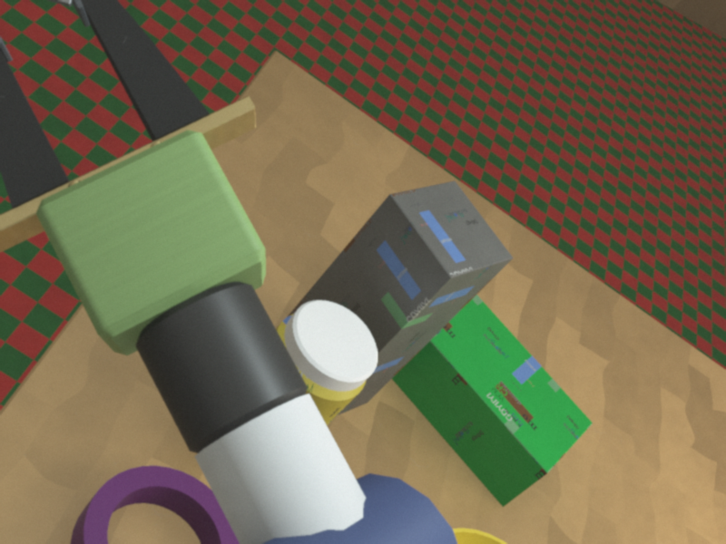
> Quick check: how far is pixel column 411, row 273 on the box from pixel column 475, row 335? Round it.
My estimate is 0.2 meters.
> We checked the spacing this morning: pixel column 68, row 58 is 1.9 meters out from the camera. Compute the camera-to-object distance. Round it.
It's 1.9 meters, as stated.
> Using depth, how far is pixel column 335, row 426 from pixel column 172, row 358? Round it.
I get 0.44 meters.
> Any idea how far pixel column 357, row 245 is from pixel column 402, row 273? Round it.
It comes to 0.04 meters.
